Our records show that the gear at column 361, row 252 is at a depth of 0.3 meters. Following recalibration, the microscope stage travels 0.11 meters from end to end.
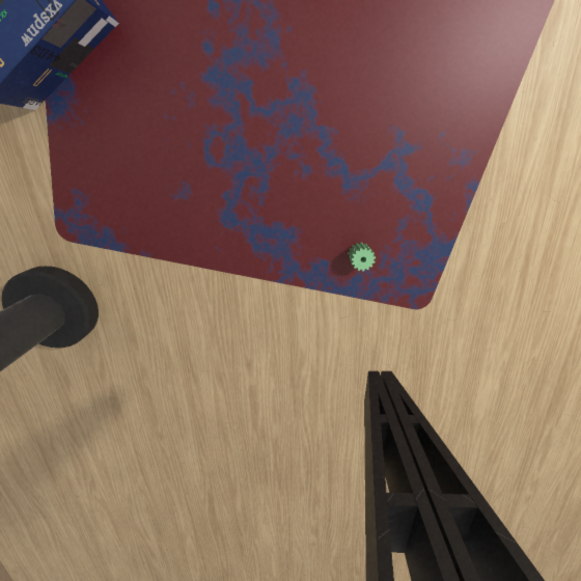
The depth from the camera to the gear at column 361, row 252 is 0.3 meters.
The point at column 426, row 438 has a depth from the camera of 0.099 meters.
